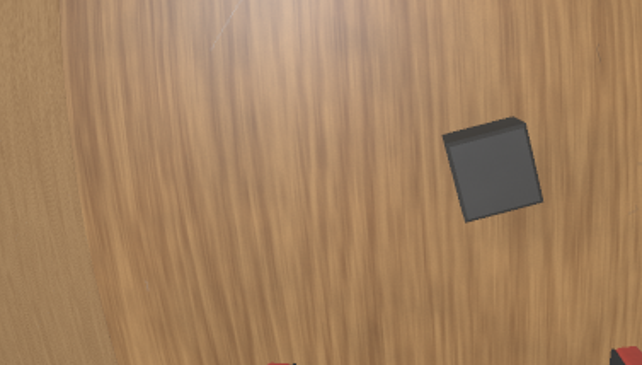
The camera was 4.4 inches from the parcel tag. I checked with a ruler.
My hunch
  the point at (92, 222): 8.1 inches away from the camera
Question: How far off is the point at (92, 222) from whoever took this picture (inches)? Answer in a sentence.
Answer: The z-distance from the camera to the point at (92, 222) is 10.6 inches.

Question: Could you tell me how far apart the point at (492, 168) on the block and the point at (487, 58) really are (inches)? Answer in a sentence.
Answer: A straight line from the point at (492, 168) on the block to the point at (487, 58) would be 2 inches long.

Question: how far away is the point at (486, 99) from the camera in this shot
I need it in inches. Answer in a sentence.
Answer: Seen from the camera, the point at (486, 99) lies at a depth of 8.8 inches.

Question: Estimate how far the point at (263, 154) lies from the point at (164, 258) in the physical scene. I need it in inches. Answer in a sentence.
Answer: The direct distance between the point at (164, 258) and the point at (263, 154) works out to 2.9 inches.

